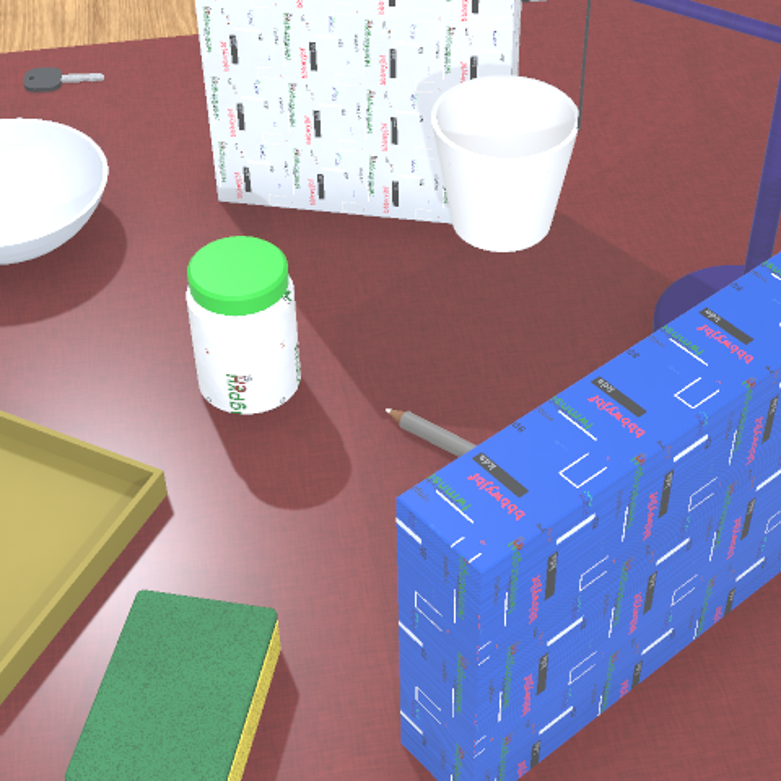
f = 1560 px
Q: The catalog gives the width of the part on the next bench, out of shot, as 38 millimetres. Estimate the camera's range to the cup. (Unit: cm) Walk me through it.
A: Physical size ≈ 7.2 cm
Edge pixels: (441, 163), (567, 163)
Size in pixels = 567 − 441 = 126 px
Depth = focal length × physical size ÷ size in pixels = 1560 × 7.2 ÷ 126 = 89.1 cm
